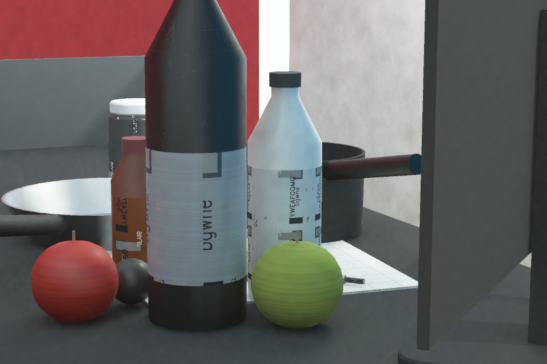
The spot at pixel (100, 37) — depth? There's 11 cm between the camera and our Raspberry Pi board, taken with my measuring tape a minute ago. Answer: Around 509 cm
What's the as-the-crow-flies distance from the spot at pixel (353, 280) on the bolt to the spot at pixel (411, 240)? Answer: Around 23 cm
